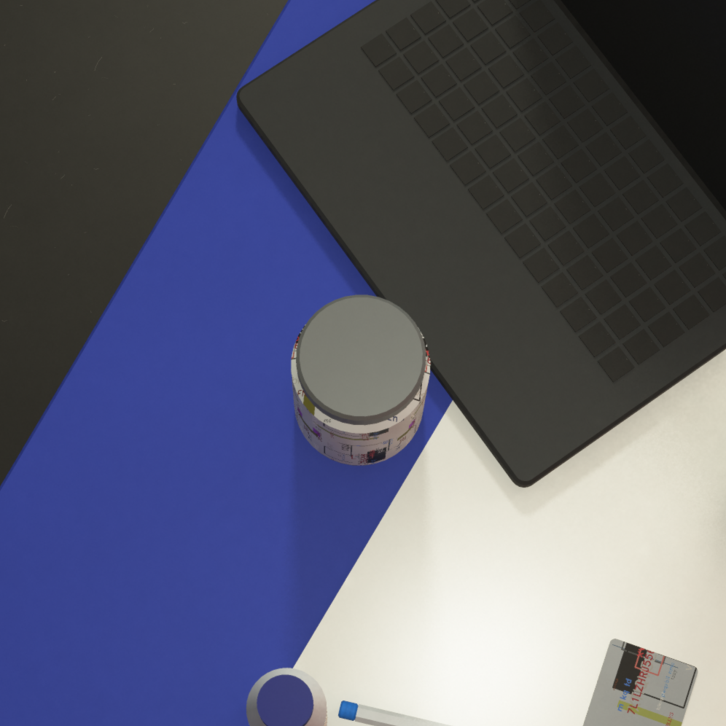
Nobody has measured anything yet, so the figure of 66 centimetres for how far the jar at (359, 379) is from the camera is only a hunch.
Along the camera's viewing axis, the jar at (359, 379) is 114 centimetres out.
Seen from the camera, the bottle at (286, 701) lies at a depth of 110 centimetres.
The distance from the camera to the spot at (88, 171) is 217 centimetres.
